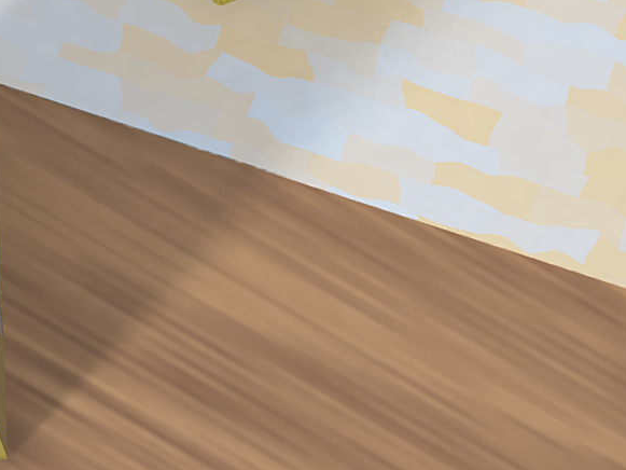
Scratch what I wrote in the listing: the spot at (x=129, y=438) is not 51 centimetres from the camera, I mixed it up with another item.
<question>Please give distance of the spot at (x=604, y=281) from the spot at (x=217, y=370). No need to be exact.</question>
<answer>11 centimetres</answer>
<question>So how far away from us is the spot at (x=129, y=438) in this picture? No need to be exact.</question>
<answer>55 centimetres</answer>
